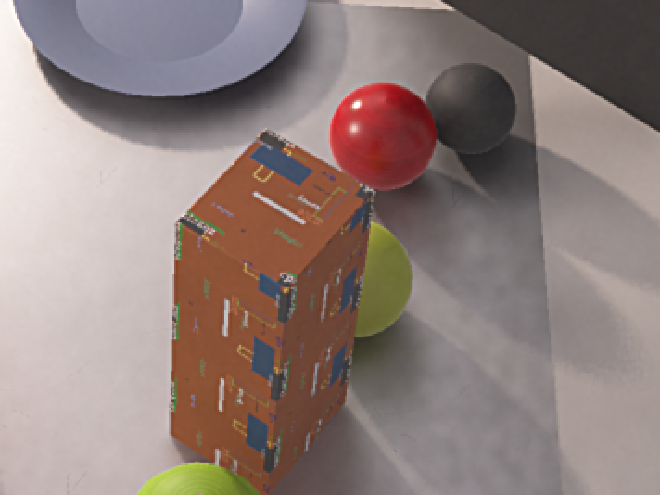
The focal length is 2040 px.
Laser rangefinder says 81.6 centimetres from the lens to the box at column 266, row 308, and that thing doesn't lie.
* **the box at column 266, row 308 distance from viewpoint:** 81.6 centimetres
